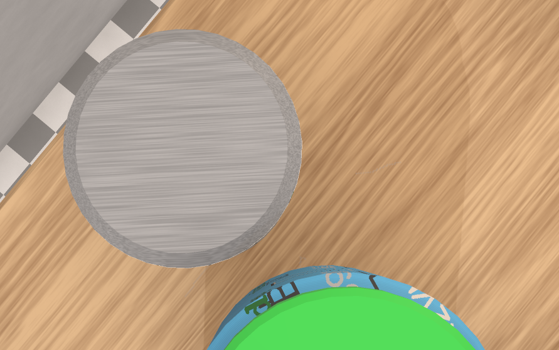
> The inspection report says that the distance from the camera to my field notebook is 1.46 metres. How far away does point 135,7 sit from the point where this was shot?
1.313 metres.
